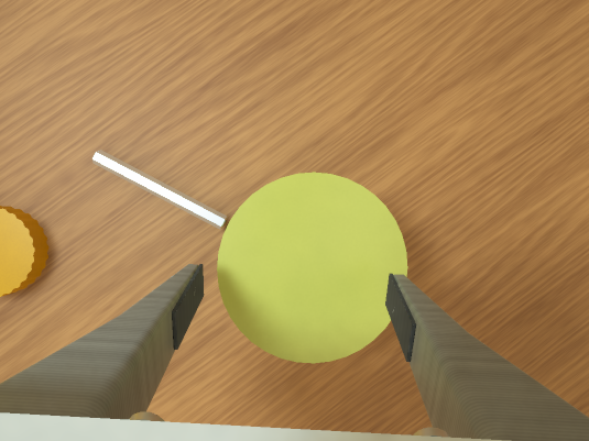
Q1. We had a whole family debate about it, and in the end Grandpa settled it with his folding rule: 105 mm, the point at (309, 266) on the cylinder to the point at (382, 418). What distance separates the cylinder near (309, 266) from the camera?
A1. 119 mm

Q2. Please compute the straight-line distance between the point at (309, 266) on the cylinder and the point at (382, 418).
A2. 105 mm

